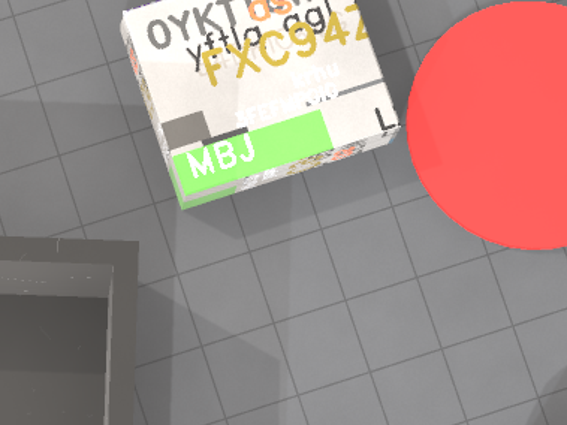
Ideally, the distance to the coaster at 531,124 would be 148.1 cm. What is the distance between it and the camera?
111.9 cm
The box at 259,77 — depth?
108.8 cm
